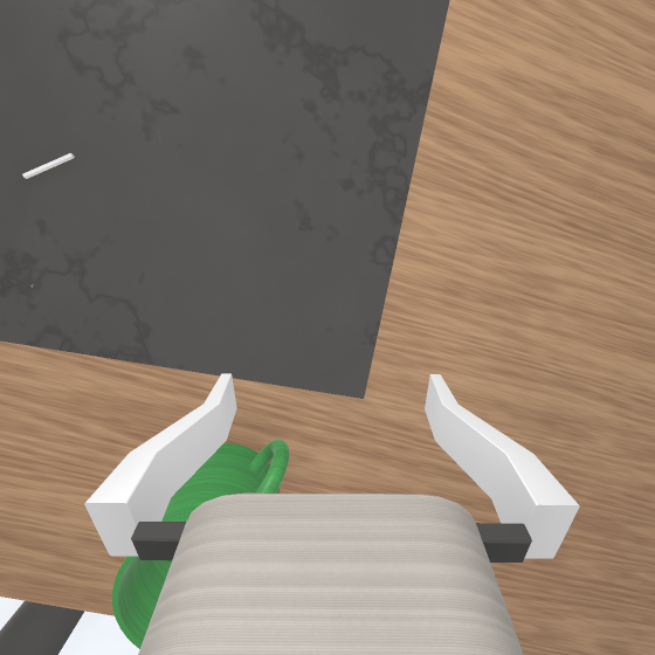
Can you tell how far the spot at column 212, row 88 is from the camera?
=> 24.2 centimetres
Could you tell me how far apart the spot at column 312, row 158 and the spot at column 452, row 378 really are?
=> 19.3 centimetres
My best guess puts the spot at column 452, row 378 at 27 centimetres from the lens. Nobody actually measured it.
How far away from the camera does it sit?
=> 28.8 centimetres
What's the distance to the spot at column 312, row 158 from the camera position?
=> 25.4 centimetres
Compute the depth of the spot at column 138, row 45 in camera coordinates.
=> 23.5 centimetres
